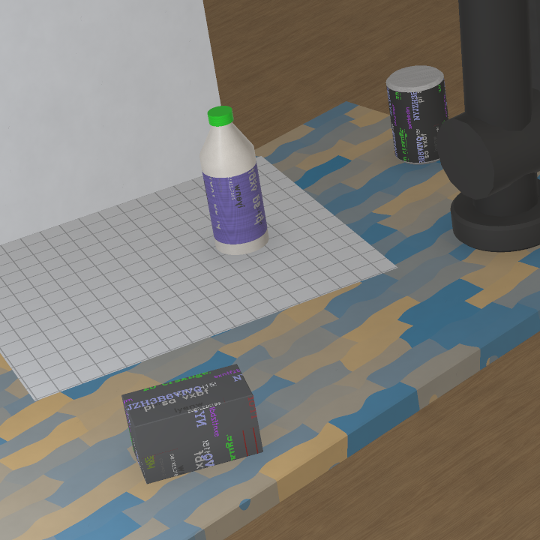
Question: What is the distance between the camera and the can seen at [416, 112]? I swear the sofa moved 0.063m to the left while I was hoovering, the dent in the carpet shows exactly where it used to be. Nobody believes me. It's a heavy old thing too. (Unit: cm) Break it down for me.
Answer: Physical size ~ 7.1 cm
Endpoints: (391, 118), (447, 111)
Apparent size = sqrt((447 - 391)**2 + (118 - 111)**2) = 56 px
Focal length ~ 1930 px
Distance = focal length * physical size / apparent size = 1930 * 7.1 / 56 = 244.7 cm
